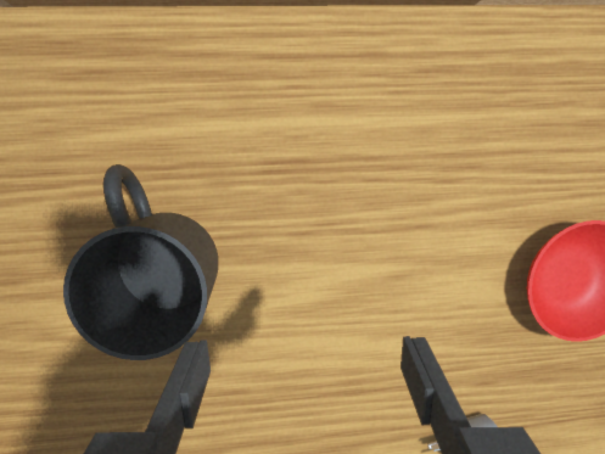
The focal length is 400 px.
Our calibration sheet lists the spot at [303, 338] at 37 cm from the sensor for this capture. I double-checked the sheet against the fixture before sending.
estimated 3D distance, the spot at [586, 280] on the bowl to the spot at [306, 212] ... 28.1 cm
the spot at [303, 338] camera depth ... 37 cm
